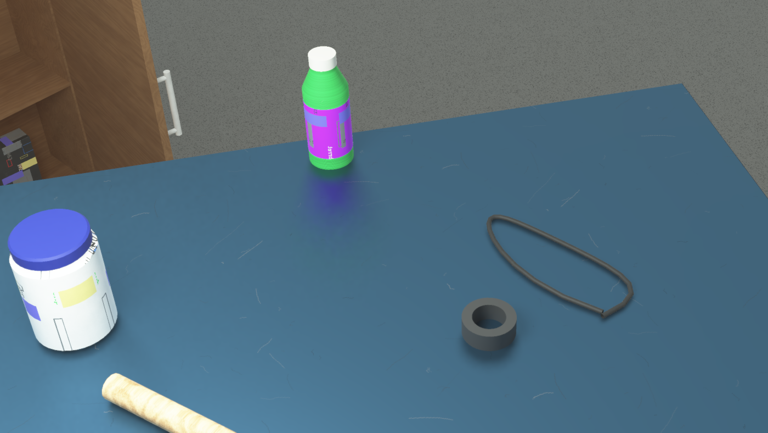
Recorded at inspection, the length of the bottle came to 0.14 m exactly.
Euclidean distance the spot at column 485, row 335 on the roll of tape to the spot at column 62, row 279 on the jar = 0.38 m
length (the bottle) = 0.14 m
